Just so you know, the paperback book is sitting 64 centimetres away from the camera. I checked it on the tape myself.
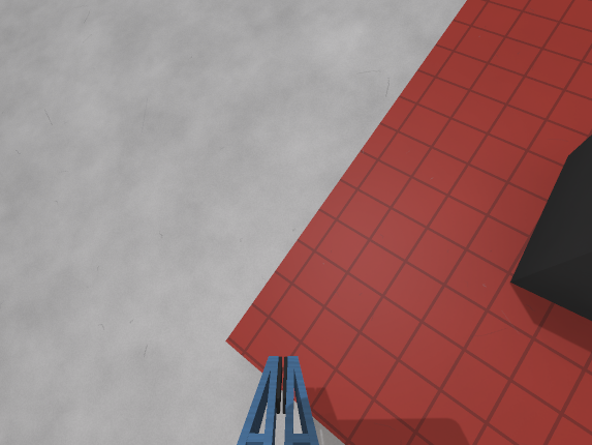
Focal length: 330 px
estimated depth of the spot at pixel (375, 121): 20.5 centimetres
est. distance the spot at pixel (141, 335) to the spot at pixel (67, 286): 6.5 centimetres
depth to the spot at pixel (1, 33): 31.6 centimetres
